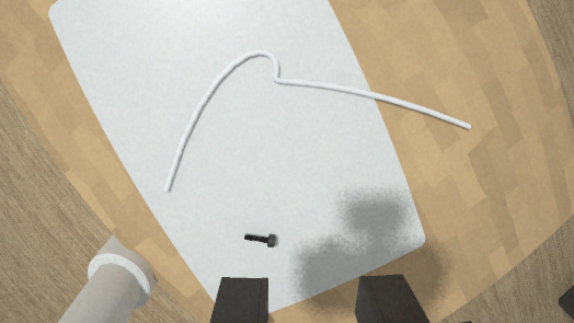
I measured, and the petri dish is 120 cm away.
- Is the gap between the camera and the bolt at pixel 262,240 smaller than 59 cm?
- yes
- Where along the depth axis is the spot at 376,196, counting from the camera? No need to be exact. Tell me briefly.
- I'd say 38 cm.
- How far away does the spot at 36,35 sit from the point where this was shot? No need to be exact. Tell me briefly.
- That's 31 cm.
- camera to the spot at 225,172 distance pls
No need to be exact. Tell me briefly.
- Close to 36 cm.
